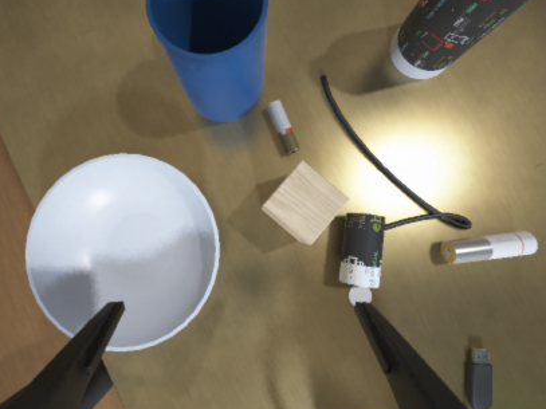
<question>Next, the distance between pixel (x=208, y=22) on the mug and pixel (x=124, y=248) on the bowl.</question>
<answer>8.6 inches</answer>
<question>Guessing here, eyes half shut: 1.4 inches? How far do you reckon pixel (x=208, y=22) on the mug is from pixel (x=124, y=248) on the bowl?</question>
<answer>8.6 inches</answer>
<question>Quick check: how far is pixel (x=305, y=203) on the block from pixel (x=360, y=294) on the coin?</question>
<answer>4.6 inches</answer>
